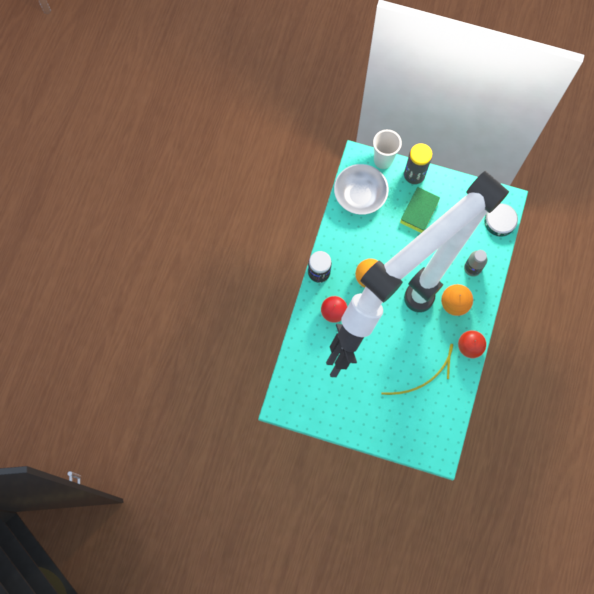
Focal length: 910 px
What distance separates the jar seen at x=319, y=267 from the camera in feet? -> 7.6
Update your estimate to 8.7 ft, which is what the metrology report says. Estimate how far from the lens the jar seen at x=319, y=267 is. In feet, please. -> 8.7
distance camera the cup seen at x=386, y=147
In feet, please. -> 9.3
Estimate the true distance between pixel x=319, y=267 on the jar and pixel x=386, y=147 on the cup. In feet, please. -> 1.6
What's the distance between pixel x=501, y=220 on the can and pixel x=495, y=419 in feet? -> 3.3
